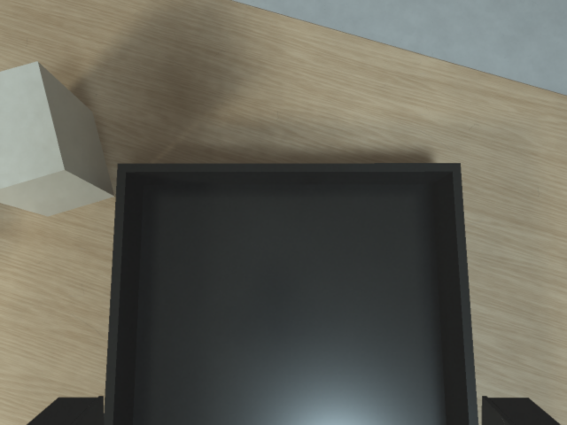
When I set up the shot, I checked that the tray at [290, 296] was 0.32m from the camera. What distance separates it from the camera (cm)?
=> 32
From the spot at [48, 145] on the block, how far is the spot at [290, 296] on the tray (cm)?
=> 18.3
